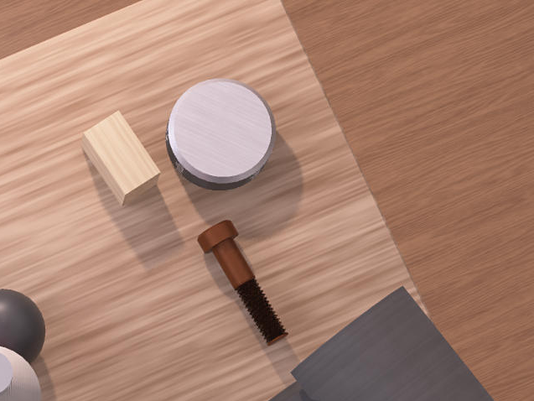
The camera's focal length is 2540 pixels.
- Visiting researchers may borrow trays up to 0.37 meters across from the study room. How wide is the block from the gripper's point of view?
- 0.04 meters wide.
